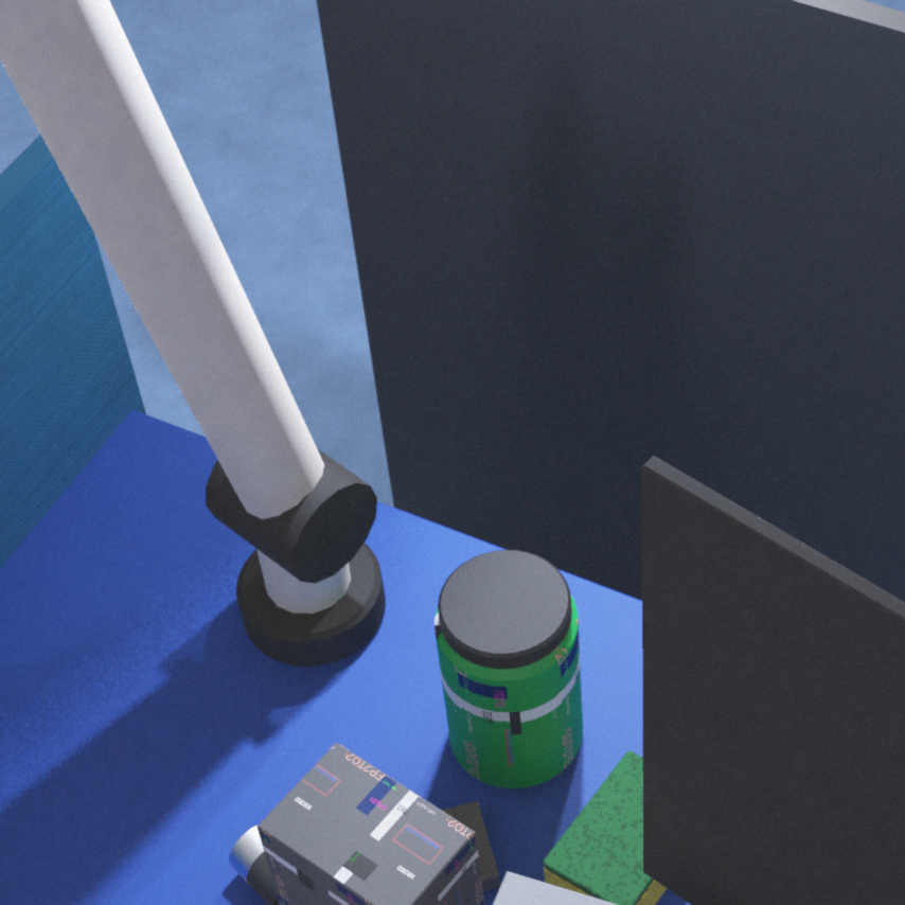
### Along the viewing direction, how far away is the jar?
Approximately 46 in.

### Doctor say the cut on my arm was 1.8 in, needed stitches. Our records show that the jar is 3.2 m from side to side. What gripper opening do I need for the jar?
It looks closer to 3.2 in, so I'd double-check that 3.2 m.

